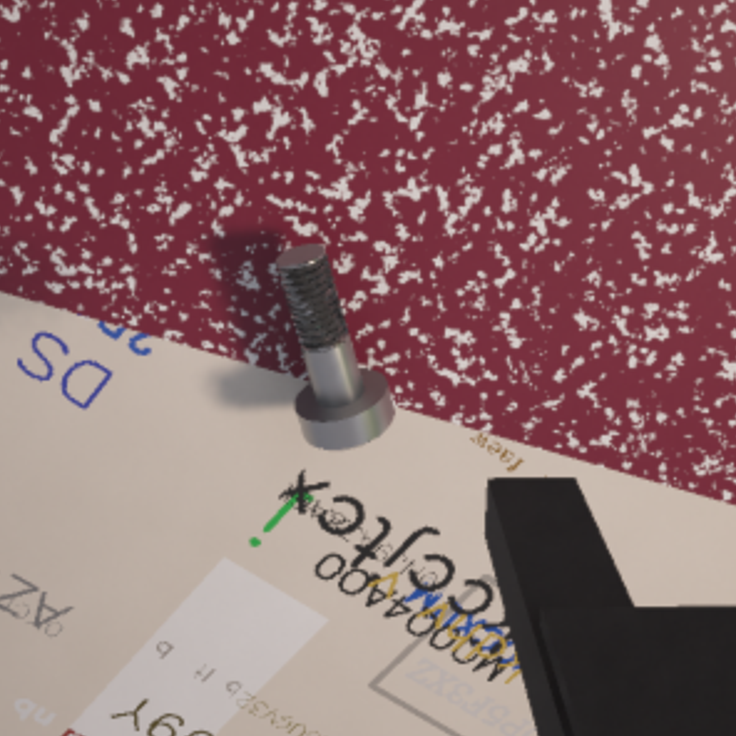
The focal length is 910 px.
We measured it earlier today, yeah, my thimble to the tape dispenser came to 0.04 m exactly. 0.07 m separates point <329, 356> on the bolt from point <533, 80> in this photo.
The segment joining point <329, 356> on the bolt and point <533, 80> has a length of 0.07 m.
